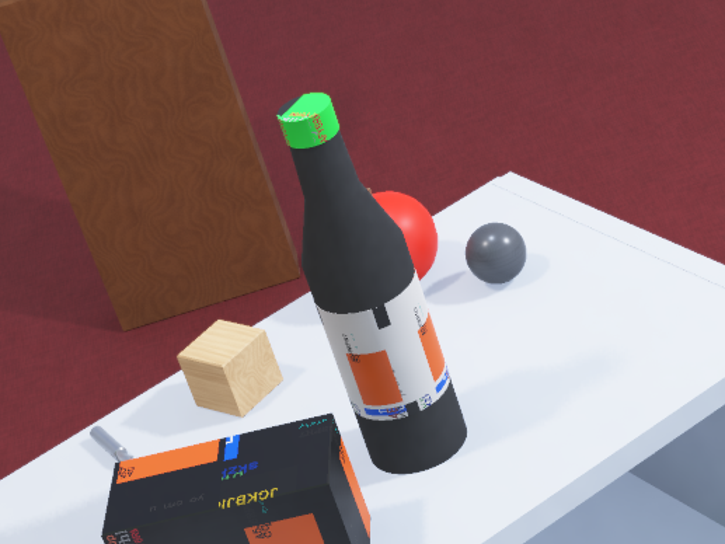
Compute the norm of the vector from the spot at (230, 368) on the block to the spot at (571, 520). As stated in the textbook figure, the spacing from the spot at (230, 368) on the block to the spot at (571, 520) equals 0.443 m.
Based on your figure, 0.443 m.

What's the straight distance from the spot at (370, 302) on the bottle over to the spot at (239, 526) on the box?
0.196 m

